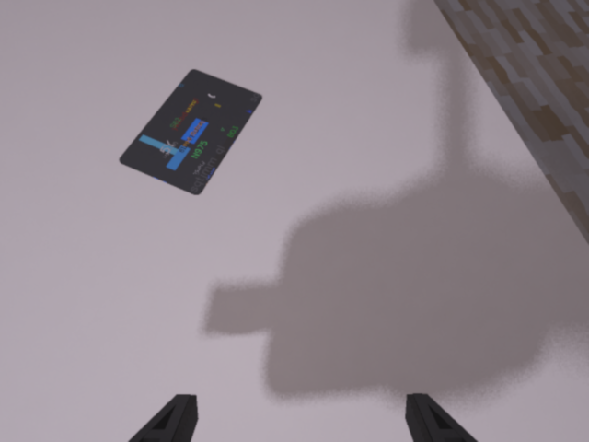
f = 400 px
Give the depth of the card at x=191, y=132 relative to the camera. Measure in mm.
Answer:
I'd say 249 millimetres.
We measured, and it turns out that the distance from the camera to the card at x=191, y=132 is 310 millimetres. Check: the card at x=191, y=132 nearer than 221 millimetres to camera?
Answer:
nope
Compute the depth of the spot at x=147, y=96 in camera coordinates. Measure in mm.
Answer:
That's 324 millimetres.
